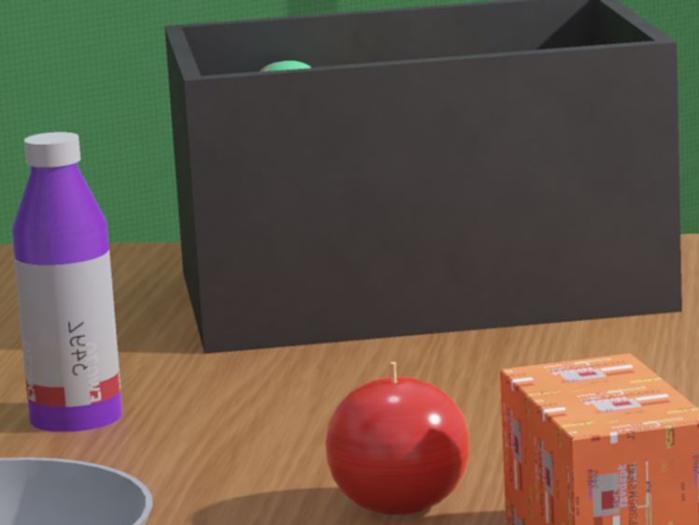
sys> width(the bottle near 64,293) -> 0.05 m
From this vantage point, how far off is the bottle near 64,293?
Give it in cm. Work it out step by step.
Real size = 5.0 cm (as stated)
Edges: (17, 286), (110, 277)
Apparent size = sqrt((110 - 17)^2 + (286 - 277)^2) = 93 px
Focal length ≈ 2710 px
Depth = focal length * real size / apparent size = 2710 * 5.0 / 93 = 145.7 cm
